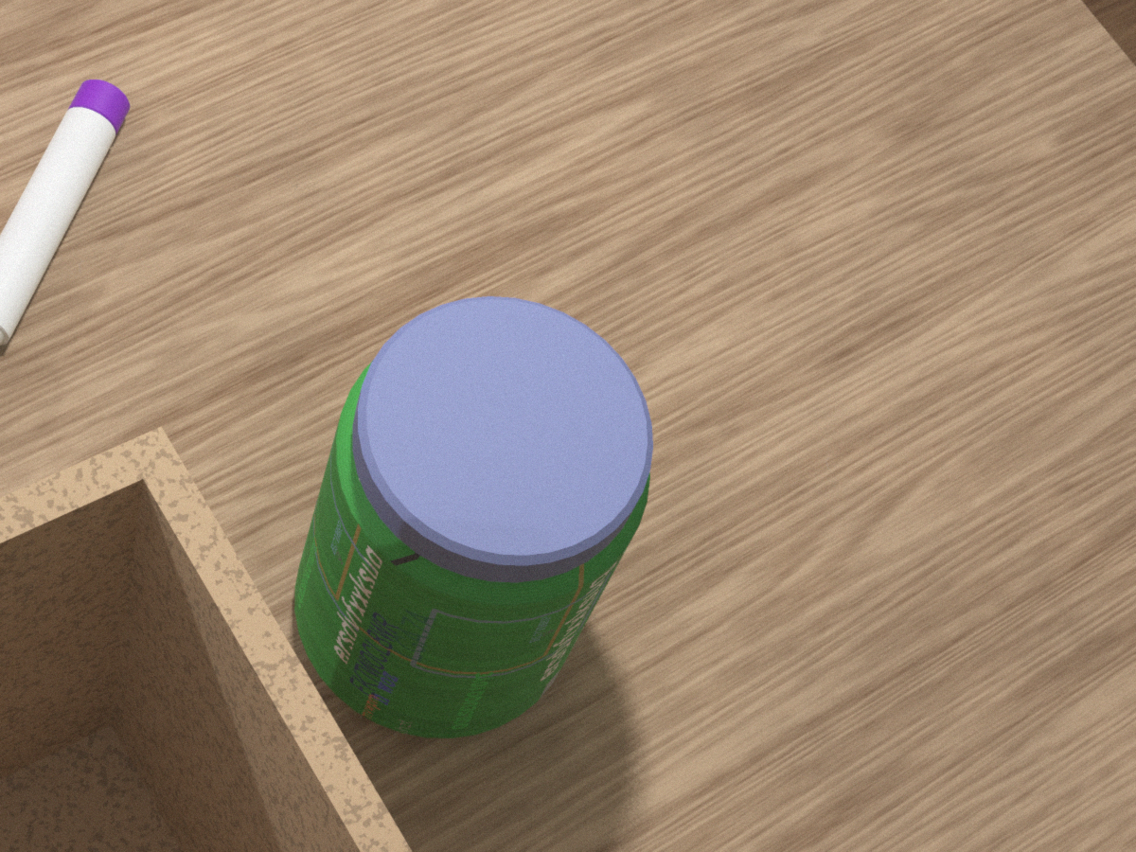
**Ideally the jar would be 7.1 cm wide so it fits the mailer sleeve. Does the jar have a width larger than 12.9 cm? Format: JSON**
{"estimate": false}

